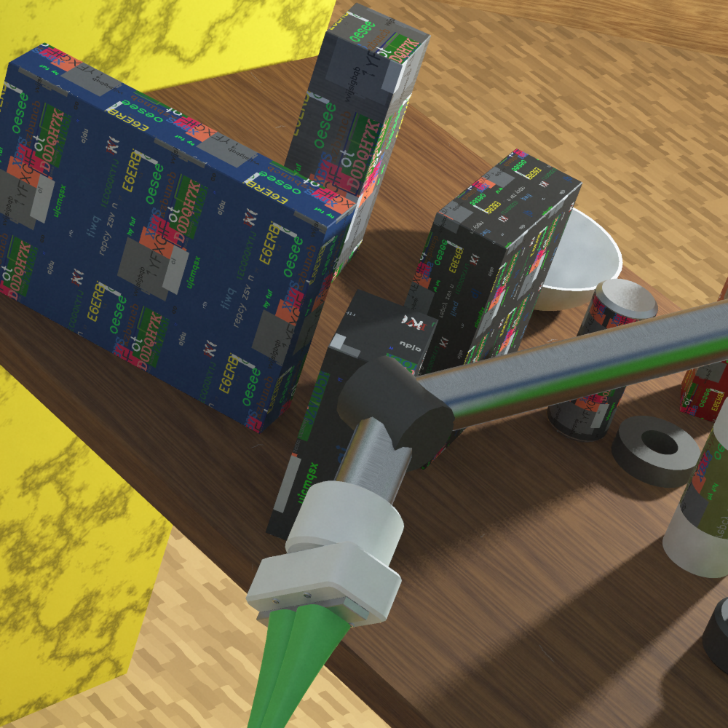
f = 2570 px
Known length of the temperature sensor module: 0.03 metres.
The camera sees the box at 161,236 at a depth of 1.96 metres.
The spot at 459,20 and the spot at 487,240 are 2.91 metres apart.
